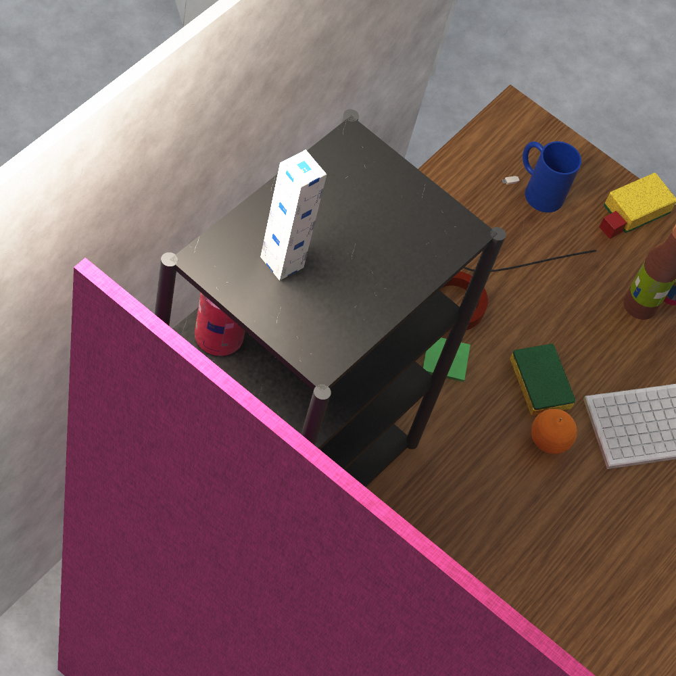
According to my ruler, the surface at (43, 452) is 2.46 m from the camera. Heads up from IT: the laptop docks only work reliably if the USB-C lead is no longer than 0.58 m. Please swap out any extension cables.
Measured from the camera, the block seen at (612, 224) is 2.52 m away.
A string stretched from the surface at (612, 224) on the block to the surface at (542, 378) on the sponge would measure 0.3 m.
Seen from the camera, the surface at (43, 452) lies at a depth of 2.46 m.
